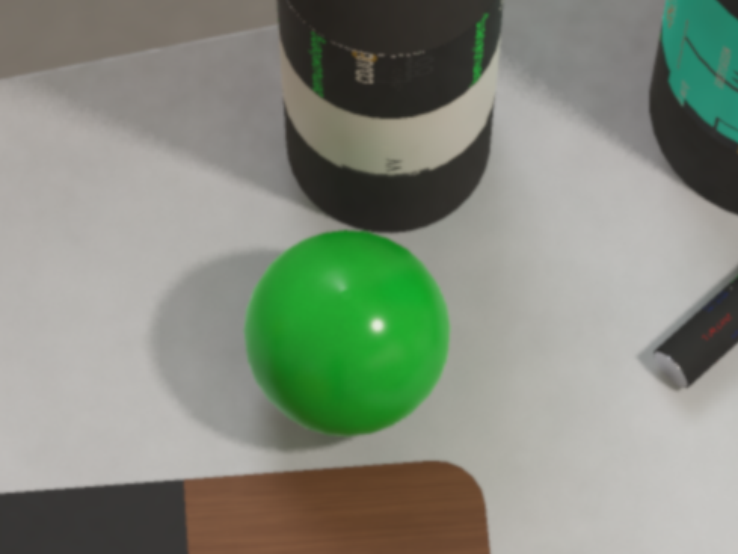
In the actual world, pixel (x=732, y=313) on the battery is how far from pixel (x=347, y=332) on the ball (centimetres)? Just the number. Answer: 11.7
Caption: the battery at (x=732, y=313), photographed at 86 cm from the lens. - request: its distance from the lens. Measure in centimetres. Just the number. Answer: 86
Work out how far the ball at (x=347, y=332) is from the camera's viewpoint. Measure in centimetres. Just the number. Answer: 81.4
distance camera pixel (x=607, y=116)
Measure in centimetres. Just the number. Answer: 89.9
